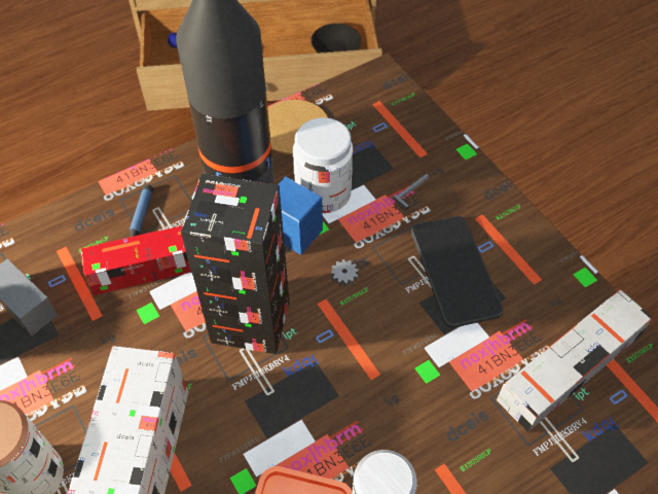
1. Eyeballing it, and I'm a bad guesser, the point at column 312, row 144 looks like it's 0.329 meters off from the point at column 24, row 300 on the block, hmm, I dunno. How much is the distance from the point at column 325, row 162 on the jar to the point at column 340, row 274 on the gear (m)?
0.131 meters.
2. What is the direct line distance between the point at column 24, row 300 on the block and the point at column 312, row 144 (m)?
0.362 meters.
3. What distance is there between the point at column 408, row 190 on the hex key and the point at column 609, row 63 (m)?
1.723 meters.
